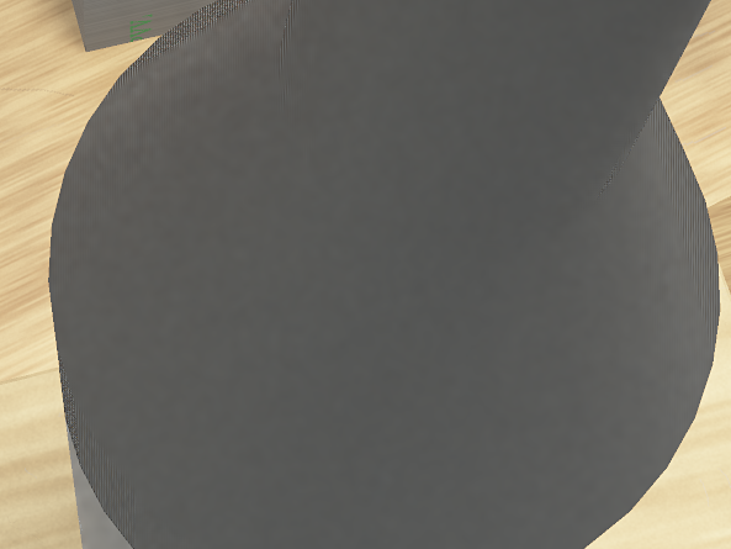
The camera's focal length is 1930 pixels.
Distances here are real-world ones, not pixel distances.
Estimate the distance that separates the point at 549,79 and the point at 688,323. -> About 7.4 cm
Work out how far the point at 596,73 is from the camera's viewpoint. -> About 13.6 cm
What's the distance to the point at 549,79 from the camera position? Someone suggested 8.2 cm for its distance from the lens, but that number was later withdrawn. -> About 13.5 cm
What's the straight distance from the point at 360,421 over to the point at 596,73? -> About 5.8 cm
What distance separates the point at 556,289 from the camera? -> About 17.3 cm
